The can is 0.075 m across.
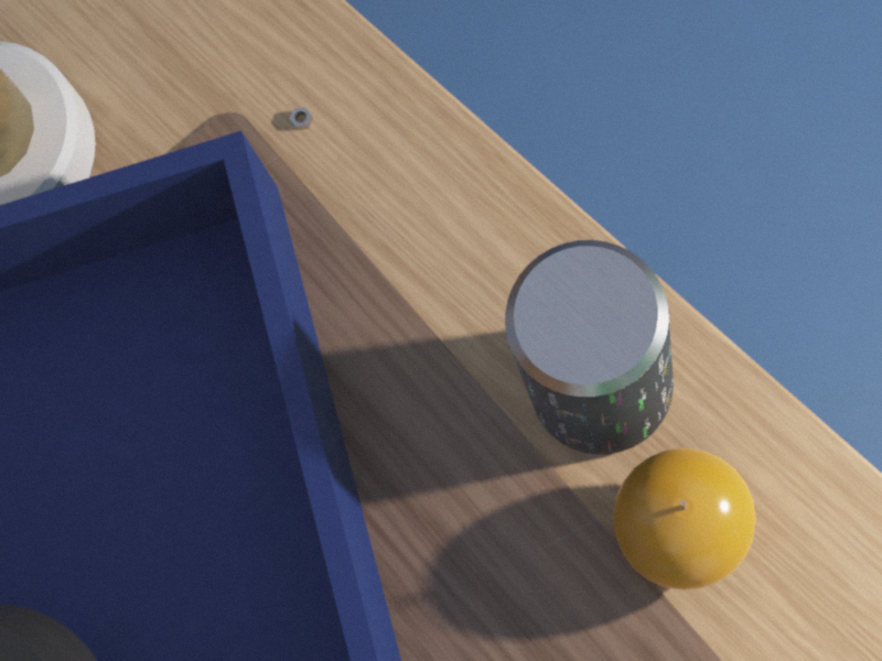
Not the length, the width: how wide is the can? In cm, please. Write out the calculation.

Actual size = 7.5 cm (as stated)
No estimate is needed, so the answer is 7.5 cm.
